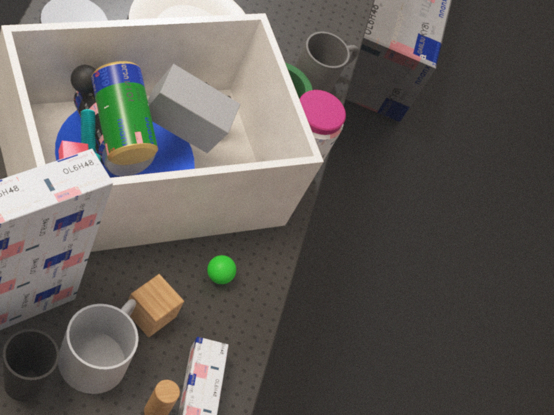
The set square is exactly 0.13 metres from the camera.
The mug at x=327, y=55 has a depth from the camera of 1.76 metres.
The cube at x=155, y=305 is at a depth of 1.41 metres.
